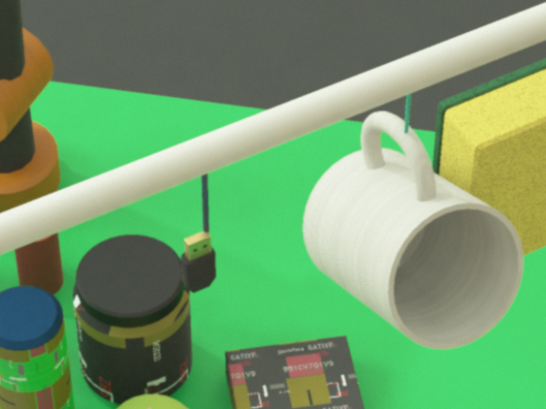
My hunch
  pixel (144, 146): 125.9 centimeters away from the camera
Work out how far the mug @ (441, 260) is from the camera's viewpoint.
103.3 centimeters.
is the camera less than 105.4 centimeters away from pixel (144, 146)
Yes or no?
No.
